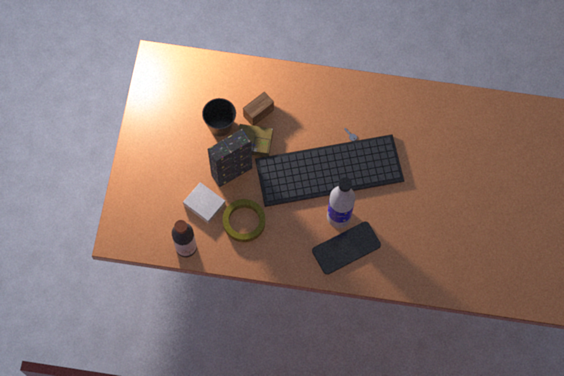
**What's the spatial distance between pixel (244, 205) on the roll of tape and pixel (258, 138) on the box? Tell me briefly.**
Roughly 0.18 meters.

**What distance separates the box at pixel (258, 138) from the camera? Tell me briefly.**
That's 2.54 meters.

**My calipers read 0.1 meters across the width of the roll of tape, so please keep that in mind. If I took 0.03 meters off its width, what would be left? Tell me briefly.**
It works out to 0.07 meters.

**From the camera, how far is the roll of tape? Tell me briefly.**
2.39 meters.

